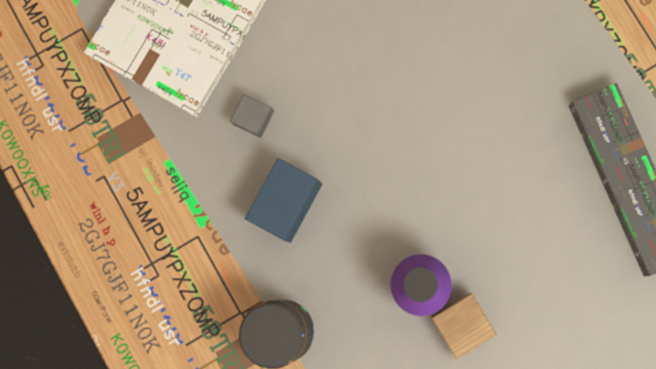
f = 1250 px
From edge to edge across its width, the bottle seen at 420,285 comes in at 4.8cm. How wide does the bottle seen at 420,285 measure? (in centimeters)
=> 4.8cm
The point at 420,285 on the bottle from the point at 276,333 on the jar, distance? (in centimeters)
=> Around 12.5cm
